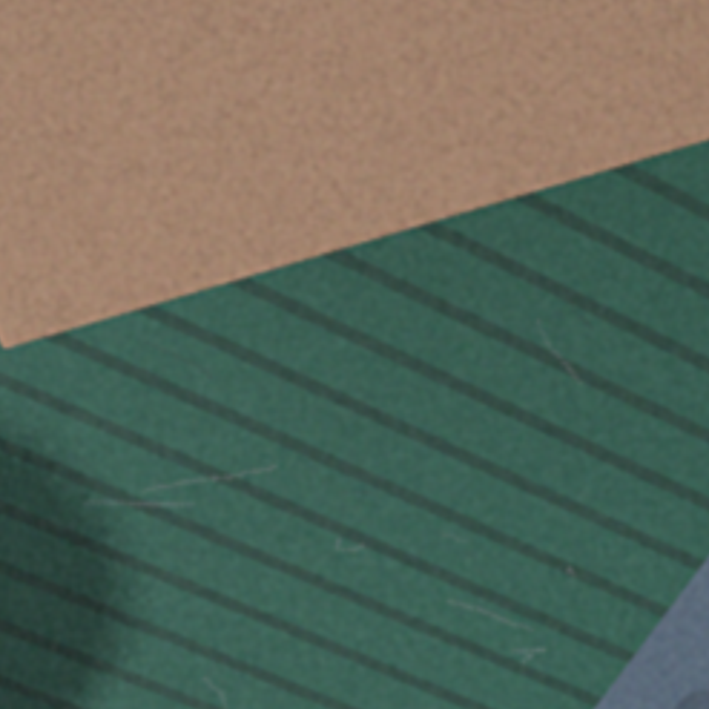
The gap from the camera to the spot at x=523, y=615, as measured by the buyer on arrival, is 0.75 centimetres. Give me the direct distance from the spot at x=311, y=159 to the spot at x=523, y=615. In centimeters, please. 18 centimetres
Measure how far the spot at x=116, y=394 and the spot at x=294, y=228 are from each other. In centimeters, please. 12.9 centimetres
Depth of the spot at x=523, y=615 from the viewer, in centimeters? 0.75 centimetres can't be right. It looks like about 34.5 centimetres.
